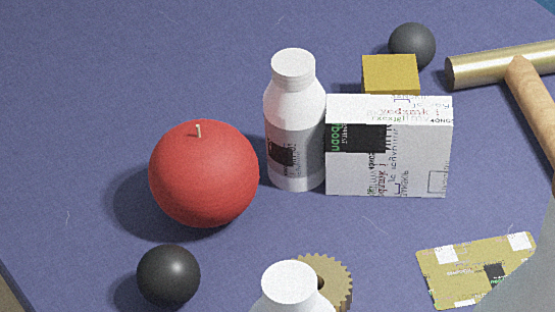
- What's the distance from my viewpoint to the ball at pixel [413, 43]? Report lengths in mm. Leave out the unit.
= 848
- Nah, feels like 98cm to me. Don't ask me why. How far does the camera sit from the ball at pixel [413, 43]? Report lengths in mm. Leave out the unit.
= 848
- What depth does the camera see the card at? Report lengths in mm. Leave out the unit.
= 741
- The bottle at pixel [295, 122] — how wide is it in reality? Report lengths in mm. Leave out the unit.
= 42
